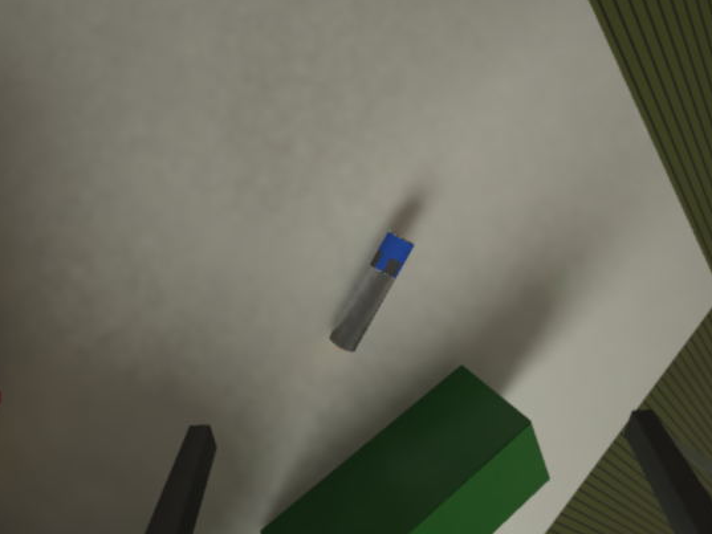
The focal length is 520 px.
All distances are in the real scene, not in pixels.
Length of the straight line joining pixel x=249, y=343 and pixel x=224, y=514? 7.2 centimetres
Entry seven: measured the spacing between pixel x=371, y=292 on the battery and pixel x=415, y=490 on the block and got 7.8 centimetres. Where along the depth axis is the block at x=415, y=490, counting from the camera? 19.4 centimetres
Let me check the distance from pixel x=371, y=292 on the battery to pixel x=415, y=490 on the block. 7.8 centimetres
